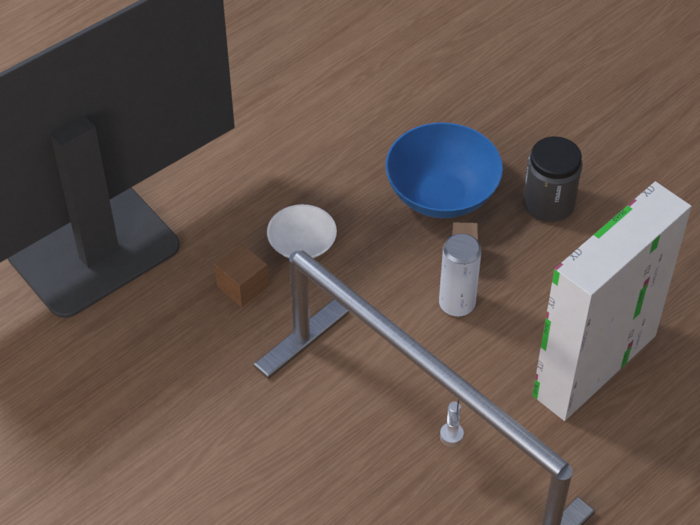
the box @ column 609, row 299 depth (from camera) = 1.93 m
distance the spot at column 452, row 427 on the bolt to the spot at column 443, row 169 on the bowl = 0.53 m
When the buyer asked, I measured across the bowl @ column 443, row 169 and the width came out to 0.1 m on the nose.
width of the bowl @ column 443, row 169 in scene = 0.1 m
